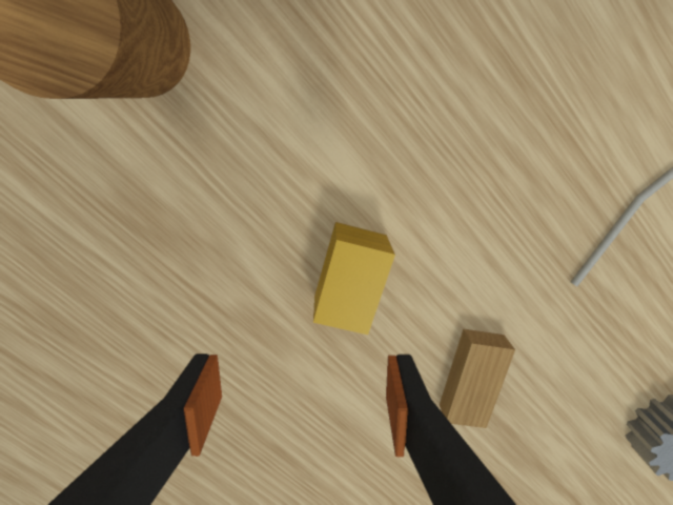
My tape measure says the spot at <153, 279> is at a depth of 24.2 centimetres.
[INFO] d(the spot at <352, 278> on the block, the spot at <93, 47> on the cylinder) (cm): 13.8
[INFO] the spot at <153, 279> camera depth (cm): 24.2
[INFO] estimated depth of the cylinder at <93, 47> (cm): 13.4
